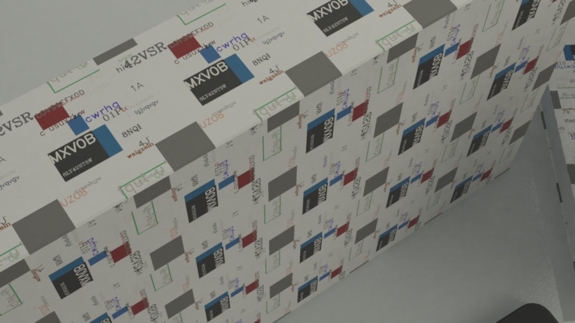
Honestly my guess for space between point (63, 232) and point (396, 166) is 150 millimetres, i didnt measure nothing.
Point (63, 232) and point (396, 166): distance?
184 millimetres
